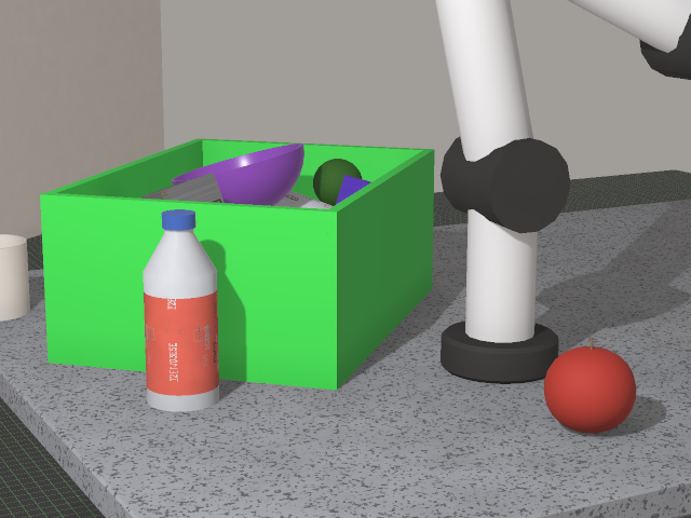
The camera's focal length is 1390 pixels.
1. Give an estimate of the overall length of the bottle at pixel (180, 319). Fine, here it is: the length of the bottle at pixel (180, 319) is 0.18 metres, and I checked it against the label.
0.18 metres
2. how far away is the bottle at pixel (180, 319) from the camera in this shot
1.23 metres
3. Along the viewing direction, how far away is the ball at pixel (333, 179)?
1.57 metres
